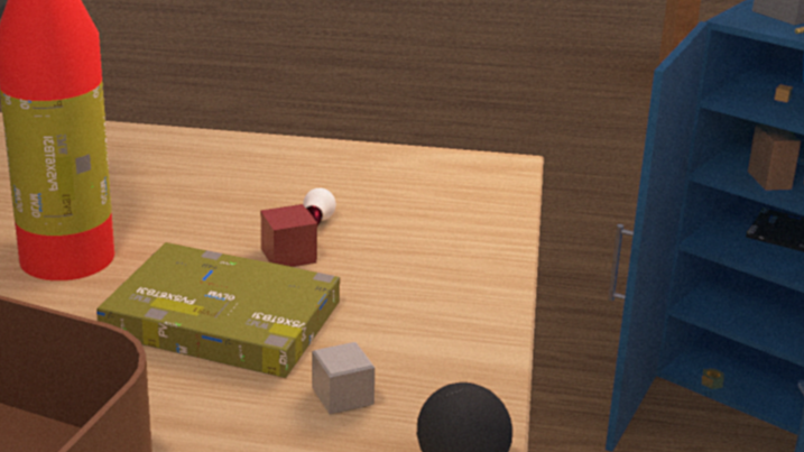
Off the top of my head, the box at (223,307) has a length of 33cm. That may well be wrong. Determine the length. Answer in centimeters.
Somewhere around 15.1cm.
